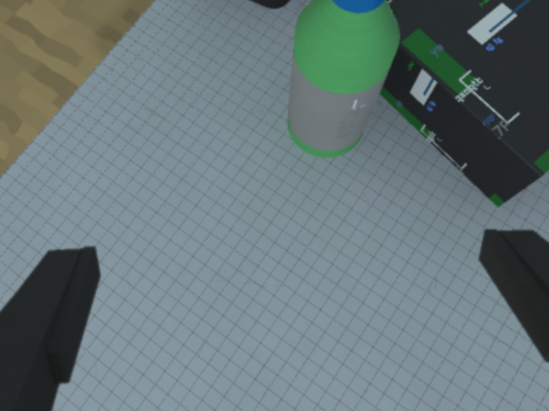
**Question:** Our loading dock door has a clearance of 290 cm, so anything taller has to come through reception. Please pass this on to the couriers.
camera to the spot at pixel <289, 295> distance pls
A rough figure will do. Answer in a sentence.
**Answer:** I'd say 41 cm.

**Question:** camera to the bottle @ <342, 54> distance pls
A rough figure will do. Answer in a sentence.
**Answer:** The bottle @ <342, 54> sits about 31 cm away.

